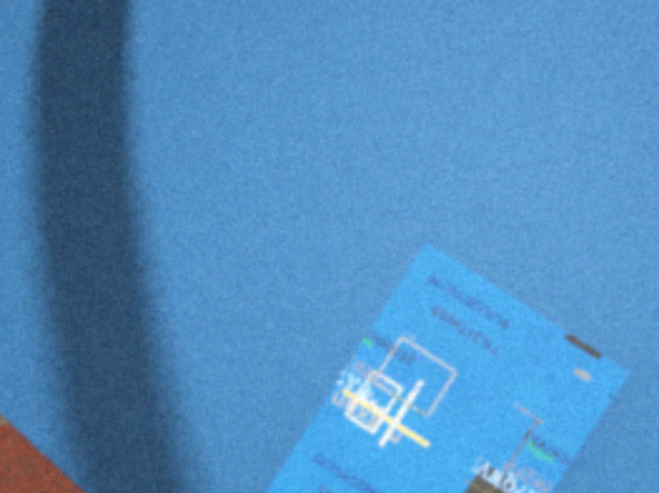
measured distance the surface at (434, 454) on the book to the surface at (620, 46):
0.257 meters
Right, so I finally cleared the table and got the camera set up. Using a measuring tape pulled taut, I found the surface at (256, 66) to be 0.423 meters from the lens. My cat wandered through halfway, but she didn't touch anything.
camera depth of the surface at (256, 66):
0.423 meters
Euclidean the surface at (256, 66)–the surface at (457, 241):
0.148 meters
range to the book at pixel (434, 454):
0.343 meters
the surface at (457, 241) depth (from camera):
0.38 meters
